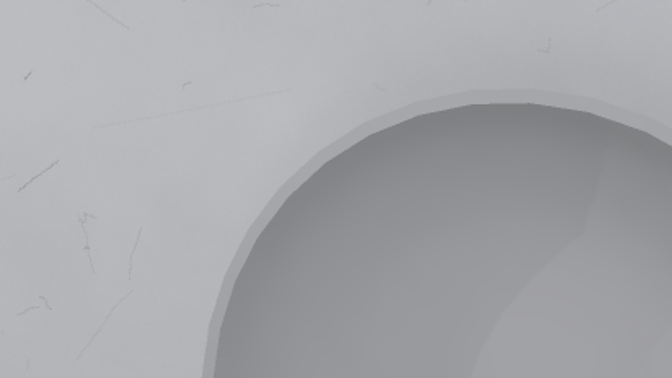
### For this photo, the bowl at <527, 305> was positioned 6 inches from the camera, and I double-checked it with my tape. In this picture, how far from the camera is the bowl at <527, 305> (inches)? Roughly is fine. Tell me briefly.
You said it's 6 inches.

